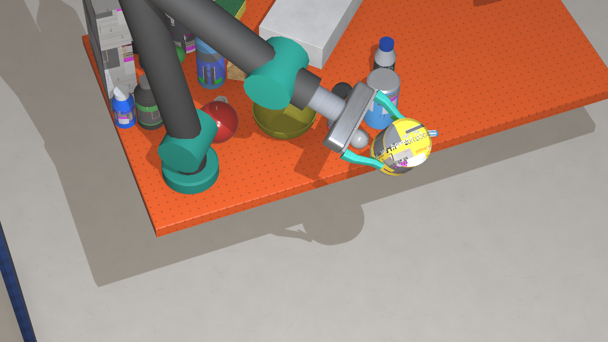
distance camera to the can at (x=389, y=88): 2.4 meters
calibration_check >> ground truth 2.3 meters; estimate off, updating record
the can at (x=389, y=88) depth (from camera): 2.3 meters
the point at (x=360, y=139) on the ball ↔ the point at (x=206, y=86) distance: 0.3 meters
